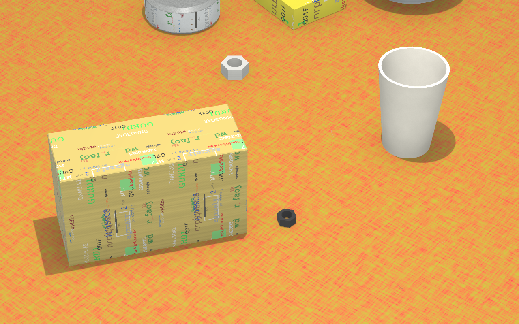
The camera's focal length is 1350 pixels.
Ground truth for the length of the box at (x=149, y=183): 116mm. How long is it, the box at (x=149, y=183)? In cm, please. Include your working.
True size ≈ 11.6 cm (as stated)
No estimate is needed, so the answer is 11.6 cm.
